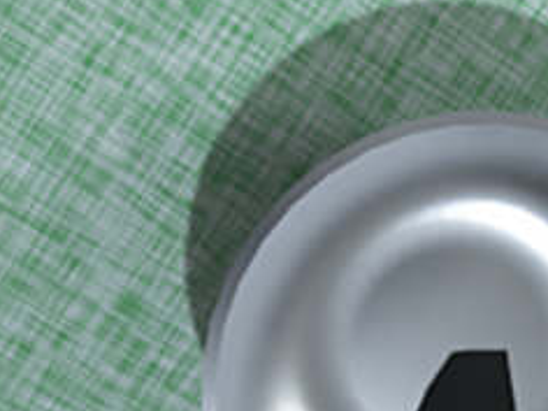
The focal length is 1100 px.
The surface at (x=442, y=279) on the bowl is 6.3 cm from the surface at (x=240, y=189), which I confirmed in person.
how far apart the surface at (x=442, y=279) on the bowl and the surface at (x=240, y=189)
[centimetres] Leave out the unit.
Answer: 6.3
